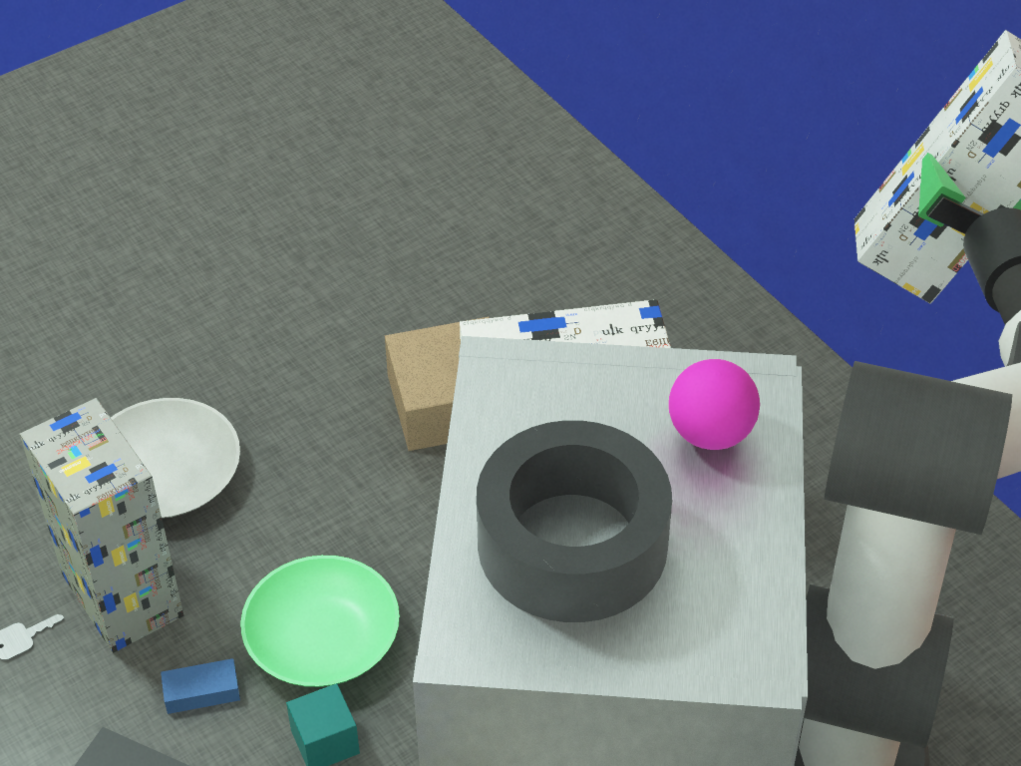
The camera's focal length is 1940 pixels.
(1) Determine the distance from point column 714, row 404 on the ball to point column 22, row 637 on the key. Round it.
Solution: 62 cm
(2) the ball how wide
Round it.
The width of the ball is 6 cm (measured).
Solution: 6 cm
